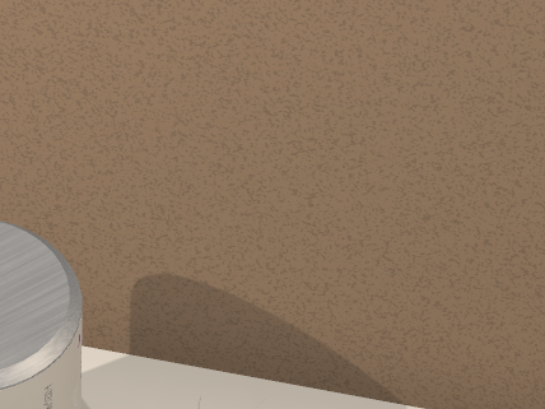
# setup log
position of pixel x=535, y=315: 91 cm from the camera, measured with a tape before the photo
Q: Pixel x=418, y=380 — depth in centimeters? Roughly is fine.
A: The depth is 94 cm.
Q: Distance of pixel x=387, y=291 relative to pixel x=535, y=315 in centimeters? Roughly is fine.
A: I get 4 cm.
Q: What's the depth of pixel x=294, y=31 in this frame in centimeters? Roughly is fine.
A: The camera is 86 cm from pixel x=294, y=31.
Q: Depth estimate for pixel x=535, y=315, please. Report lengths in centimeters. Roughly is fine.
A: I'll go with the given 91 cm.
